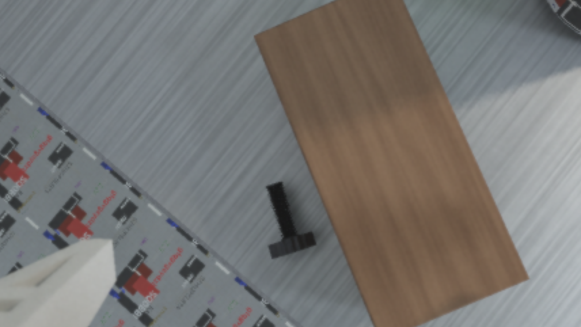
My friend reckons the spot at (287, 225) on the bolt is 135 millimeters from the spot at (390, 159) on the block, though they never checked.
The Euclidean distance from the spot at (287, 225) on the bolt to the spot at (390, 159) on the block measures 47 millimeters.
